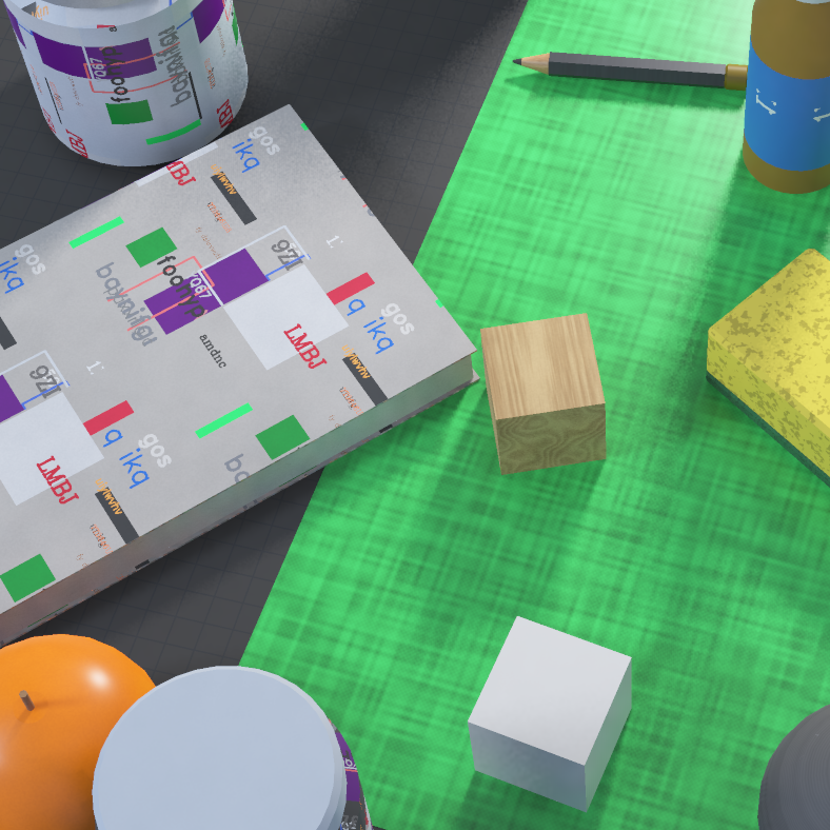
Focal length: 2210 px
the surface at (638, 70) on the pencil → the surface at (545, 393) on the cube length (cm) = 18.1
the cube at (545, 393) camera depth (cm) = 78.8
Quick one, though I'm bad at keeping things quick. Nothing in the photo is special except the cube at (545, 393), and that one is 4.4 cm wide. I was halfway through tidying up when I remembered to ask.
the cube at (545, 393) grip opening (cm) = 4.4
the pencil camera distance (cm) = 99
